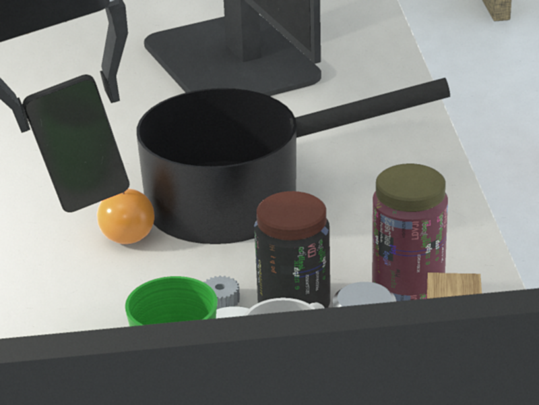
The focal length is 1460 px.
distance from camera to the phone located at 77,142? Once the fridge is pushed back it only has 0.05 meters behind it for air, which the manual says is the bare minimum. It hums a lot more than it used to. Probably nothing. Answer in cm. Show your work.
Physical span: about 6.7 cm
Opposite edges: (42, 156), (111, 130)
Span in pixels = sqrt((111 - 42)^2 + (156 - 130)^2) = 74 px
Depth = focal length * physical span / span in pixels = 1460 * 6.7 / 74 = 132.2 cm
